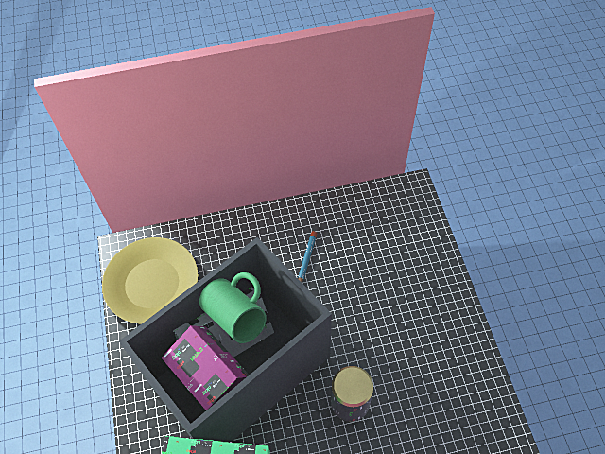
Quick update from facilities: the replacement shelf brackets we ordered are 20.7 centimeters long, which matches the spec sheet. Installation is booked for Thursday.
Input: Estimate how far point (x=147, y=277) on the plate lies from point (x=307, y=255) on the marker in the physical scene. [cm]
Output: About 34.1 centimetres
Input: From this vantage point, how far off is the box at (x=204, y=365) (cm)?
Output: About 112.1 centimetres
